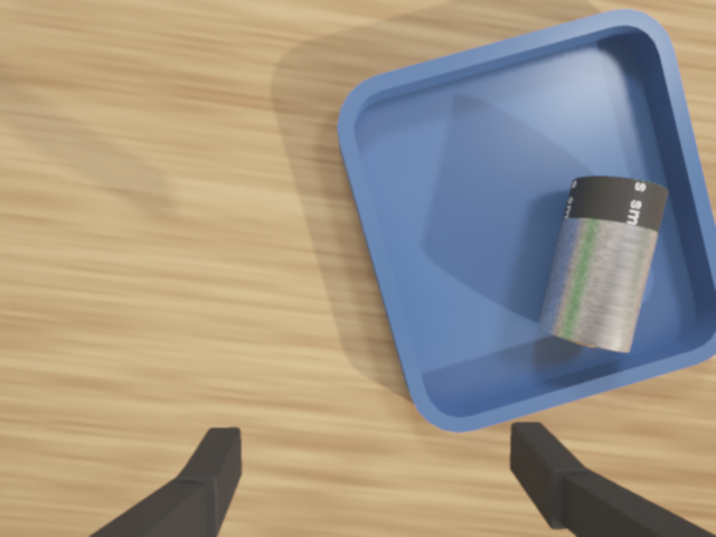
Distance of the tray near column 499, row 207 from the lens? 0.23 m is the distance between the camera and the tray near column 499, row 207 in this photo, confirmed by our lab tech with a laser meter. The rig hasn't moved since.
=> You said it's 0.23 m.
